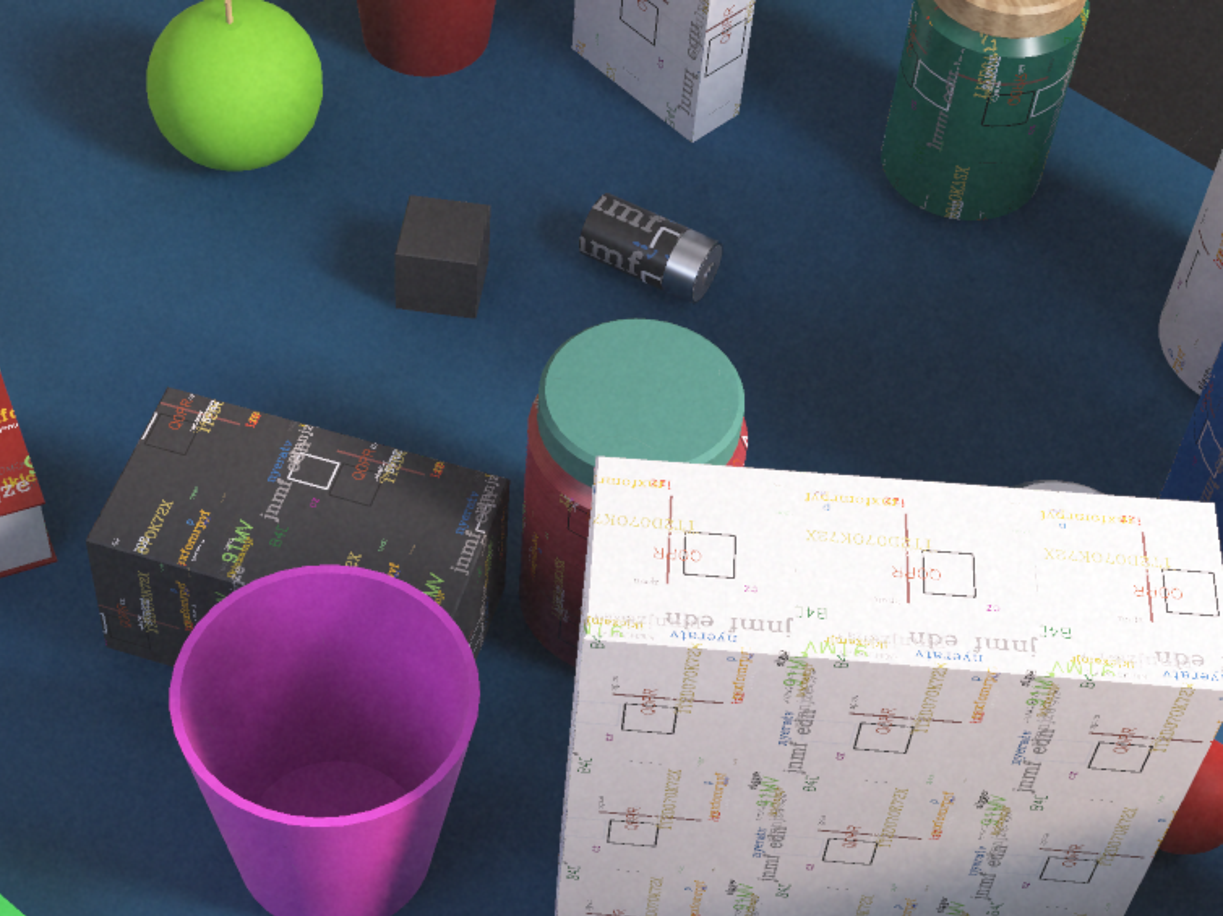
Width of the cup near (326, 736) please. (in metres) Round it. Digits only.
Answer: 0.09
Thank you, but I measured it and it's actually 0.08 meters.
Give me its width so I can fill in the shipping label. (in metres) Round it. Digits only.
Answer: 0.08
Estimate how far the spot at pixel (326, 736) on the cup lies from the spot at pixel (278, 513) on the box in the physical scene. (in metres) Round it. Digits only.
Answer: 0.07
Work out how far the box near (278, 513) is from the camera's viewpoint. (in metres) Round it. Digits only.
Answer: 0.71
